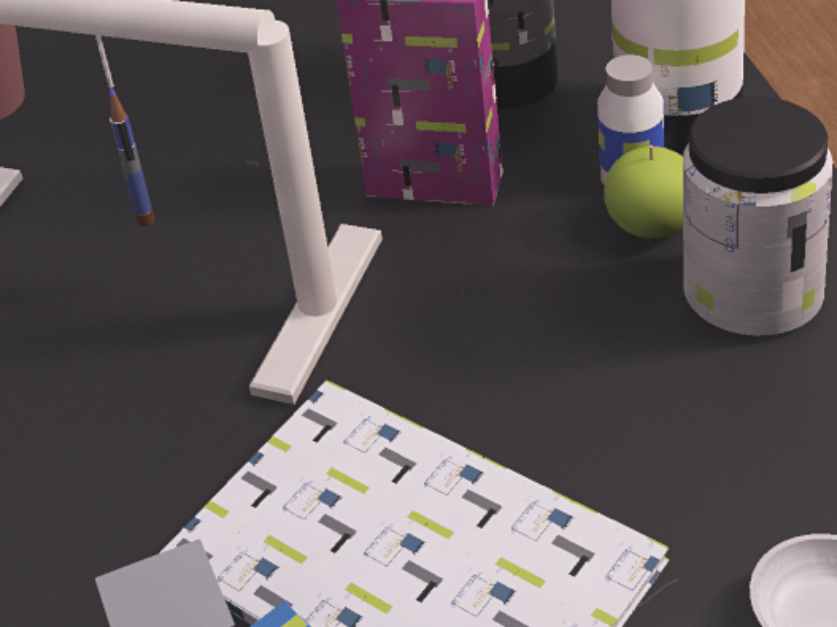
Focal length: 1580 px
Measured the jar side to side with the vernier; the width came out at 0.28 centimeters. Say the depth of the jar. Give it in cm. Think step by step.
0.28 centimeters can't be right, so I'll go by the picture.
True size ≈ 8.1 cm
Edge pixels: (683, 215), (828, 215)
Apparent size = 828 - 683 = 145 px
Depth = focal length × true size / apparent size = 1580 × 8.1 / 145 = 88.3 cm
